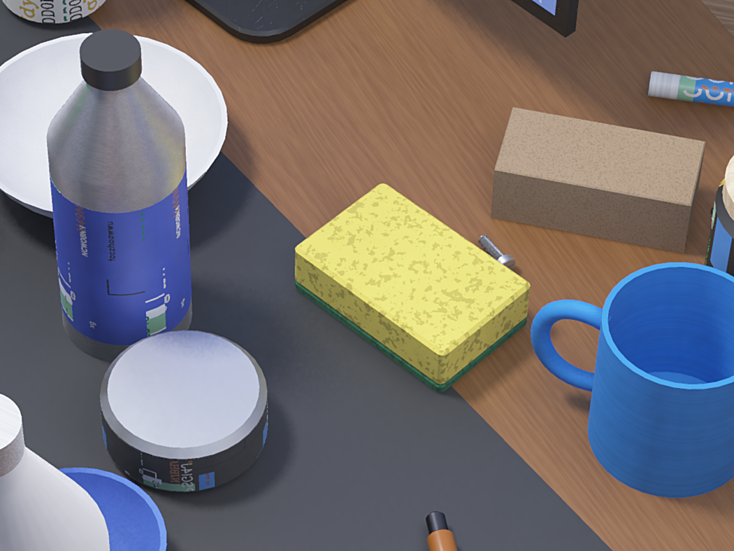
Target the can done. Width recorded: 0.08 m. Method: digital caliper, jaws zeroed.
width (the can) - 0.08 m.
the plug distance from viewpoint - 1.29 m.
